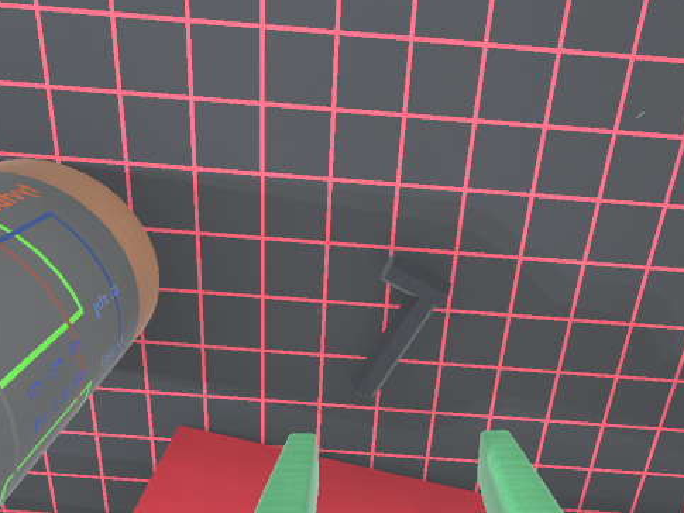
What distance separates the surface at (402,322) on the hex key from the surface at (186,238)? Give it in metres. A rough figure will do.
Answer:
Roughly 0.06 meters.
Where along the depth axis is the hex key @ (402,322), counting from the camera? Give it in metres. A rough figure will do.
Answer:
Roughly 0.16 meters.
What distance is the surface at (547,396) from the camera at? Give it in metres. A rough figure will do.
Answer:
Roughly 0.17 meters.
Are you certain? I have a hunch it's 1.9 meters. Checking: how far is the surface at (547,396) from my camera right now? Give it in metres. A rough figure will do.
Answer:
Roughly 0.17 meters.
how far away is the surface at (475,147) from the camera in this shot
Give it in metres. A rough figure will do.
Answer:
Roughly 0.15 meters.
